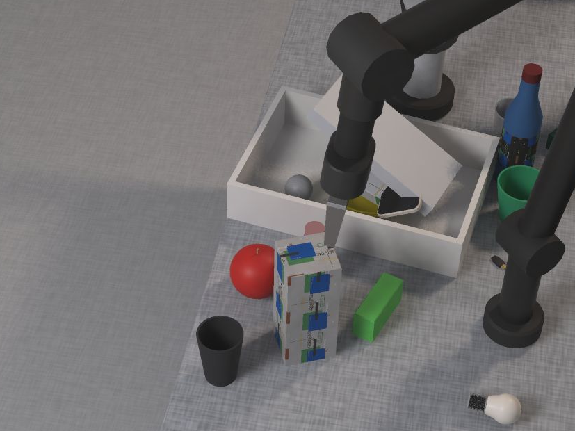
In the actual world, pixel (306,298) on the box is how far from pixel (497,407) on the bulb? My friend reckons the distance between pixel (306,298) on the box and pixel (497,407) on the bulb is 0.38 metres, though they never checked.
0.3 metres
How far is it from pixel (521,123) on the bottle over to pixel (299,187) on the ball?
0.37 metres
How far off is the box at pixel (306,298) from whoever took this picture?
1.81 metres
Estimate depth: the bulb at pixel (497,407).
1.82 metres
